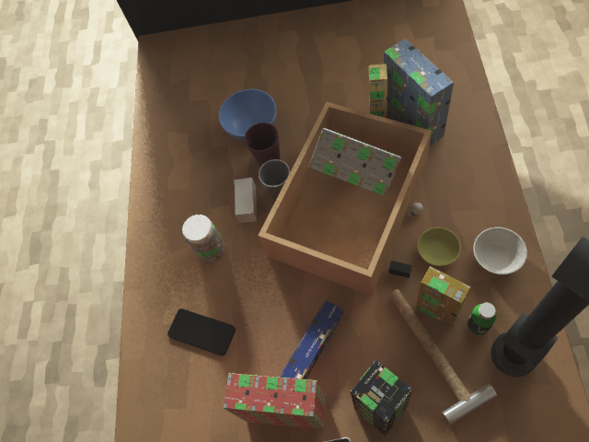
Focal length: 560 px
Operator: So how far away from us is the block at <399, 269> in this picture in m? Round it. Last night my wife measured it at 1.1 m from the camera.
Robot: 1.1
